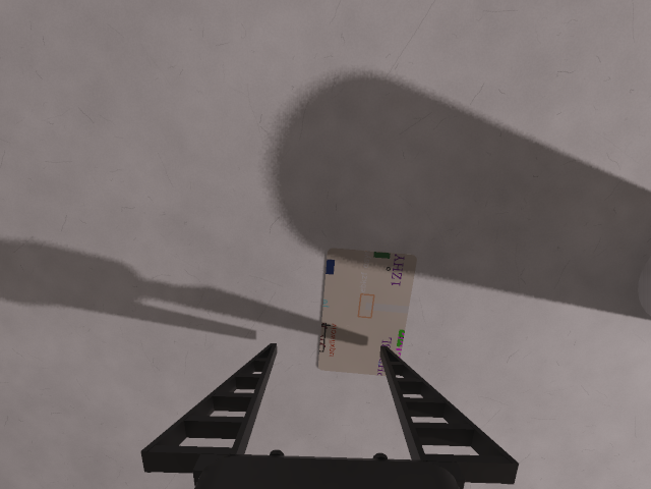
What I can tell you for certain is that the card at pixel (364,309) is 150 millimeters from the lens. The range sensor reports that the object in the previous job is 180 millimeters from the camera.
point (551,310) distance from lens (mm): 147
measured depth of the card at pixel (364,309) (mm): 150
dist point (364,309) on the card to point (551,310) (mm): 117
